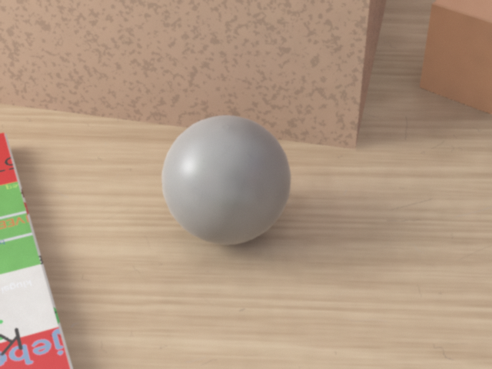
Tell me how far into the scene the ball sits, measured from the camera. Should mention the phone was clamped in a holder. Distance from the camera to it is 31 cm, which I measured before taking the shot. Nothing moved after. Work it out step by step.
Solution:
Distance = 31.0 cm (given)
So the depth is 31.0 cm.
